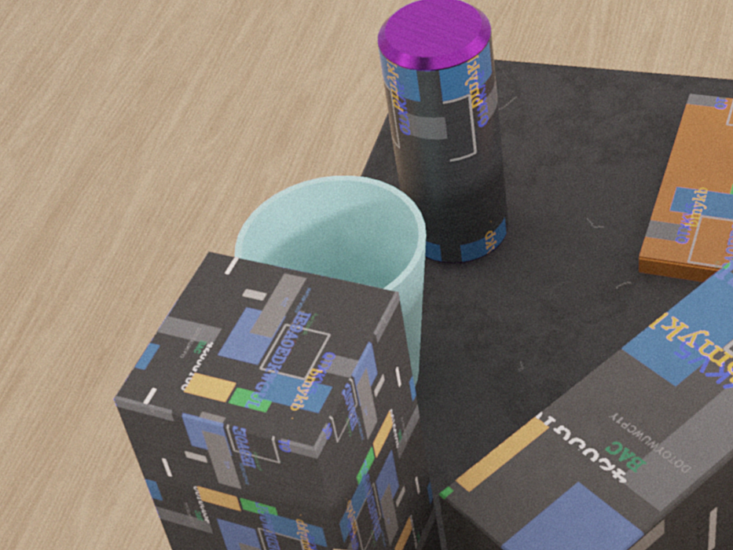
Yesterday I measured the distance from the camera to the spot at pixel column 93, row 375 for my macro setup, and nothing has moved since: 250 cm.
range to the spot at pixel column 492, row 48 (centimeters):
92.3
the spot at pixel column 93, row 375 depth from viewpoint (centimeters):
250
